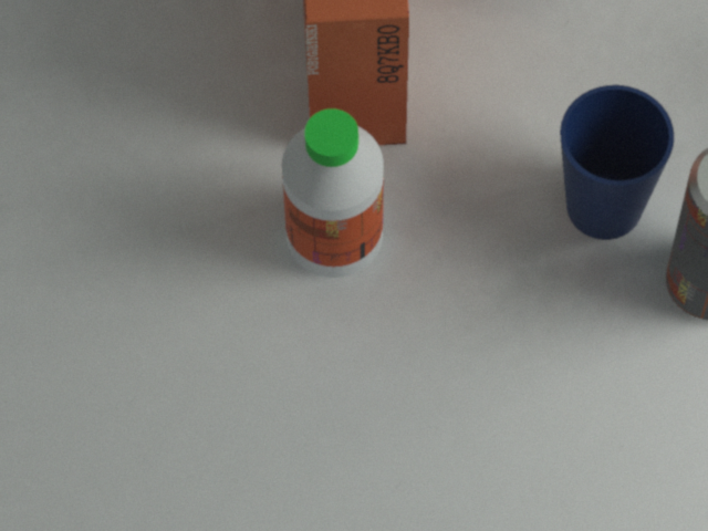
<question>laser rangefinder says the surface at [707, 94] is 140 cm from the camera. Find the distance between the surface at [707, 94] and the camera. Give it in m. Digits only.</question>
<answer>1.4</answer>
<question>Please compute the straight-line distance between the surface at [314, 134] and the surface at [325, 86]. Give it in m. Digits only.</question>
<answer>0.07</answer>
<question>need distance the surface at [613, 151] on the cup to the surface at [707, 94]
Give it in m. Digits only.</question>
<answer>0.08</answer>
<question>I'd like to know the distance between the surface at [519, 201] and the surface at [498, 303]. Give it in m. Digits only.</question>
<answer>0.06</answer>
